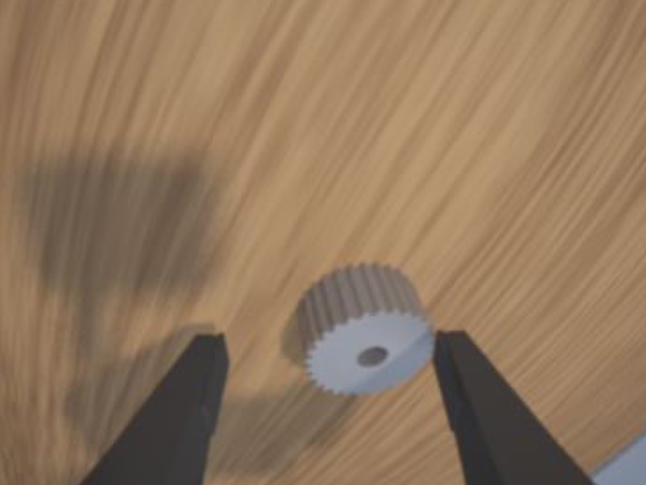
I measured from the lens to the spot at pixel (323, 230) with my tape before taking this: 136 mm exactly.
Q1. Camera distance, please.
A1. 136 mm

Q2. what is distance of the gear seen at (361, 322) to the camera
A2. 130 mm

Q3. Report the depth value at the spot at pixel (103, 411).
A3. 178 mm

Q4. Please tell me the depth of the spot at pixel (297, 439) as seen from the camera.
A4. 211 mm

